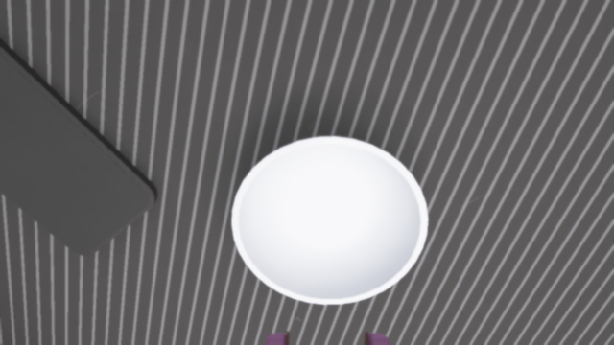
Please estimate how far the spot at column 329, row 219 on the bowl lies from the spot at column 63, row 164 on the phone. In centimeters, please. Straight line: 14.3 centimetres.
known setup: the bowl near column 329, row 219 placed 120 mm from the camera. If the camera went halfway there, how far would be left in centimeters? It works out to 6 centimetres.
